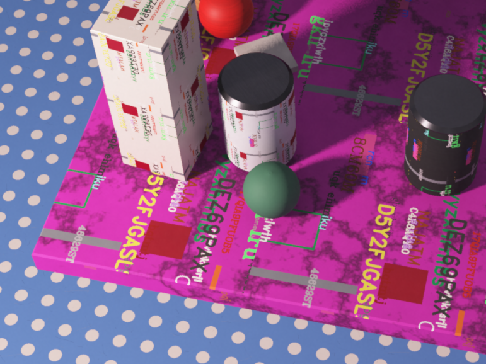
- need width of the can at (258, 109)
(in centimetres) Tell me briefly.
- Measured across, the can at (258, 109) comes to 7.2 cm.
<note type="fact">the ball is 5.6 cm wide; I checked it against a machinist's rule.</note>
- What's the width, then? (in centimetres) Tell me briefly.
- The true width of the ball is 5.6 cm.
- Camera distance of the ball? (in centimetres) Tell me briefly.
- Measured from the camera, the ball is 112.5 cm away.
